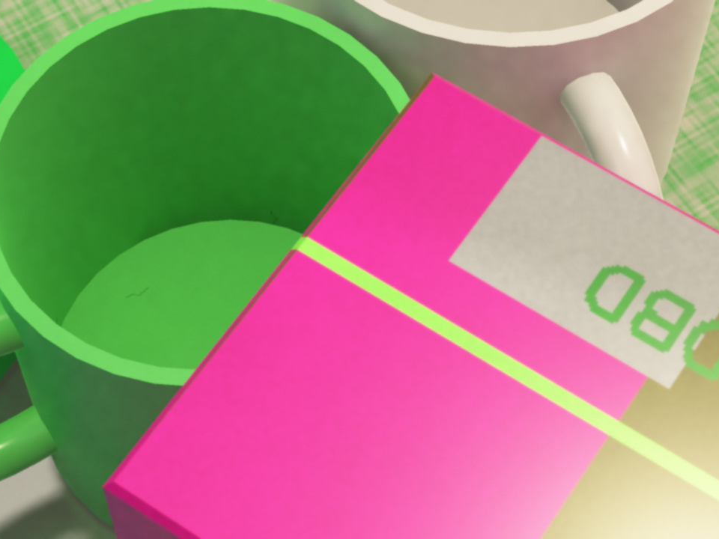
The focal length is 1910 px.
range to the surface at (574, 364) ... 0.18 meters
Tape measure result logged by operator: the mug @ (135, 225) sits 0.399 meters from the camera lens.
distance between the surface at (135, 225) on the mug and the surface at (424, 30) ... 0.095 meters
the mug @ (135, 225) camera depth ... 0.399 meters
